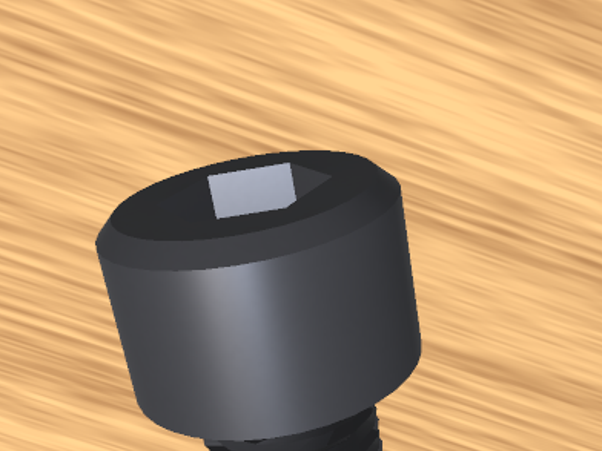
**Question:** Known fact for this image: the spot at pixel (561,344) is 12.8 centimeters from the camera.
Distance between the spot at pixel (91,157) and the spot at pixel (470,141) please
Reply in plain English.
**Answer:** I get 4.8 centimeters.

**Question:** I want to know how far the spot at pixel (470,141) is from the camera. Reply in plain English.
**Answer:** 11.9 centimeters from the camera.

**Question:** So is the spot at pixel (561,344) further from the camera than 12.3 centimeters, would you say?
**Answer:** Yep

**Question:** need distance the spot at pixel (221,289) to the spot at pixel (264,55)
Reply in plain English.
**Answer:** I get 3.8 centimeters.

